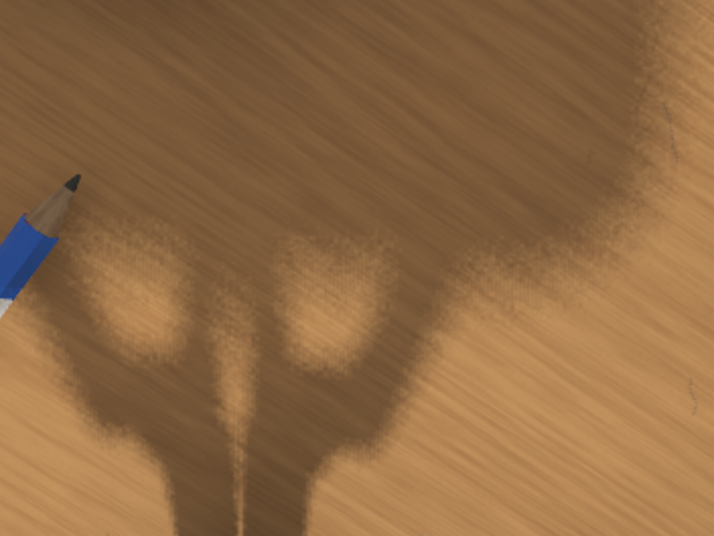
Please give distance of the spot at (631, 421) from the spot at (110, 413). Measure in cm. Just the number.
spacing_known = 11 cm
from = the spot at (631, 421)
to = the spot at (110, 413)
11
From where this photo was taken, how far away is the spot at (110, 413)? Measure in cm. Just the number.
15.9
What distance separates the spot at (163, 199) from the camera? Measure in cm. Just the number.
15.1
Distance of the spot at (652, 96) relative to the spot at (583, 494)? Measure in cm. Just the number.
8.4
